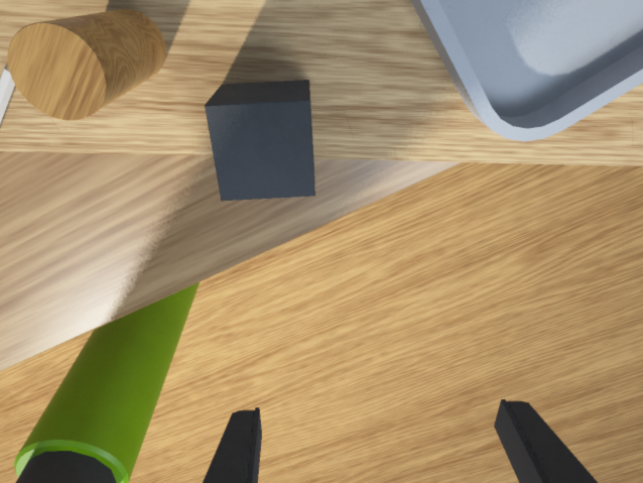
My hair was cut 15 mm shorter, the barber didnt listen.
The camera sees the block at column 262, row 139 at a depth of 201 mm.
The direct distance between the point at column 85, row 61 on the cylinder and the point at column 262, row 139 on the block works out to 74 mm.
